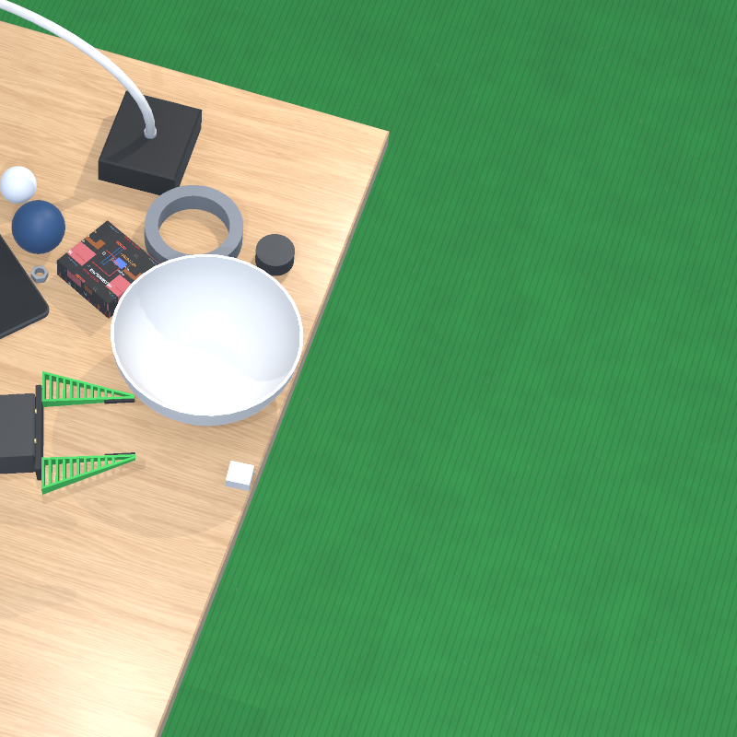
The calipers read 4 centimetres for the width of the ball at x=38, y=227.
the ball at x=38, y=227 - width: 4 centimetres
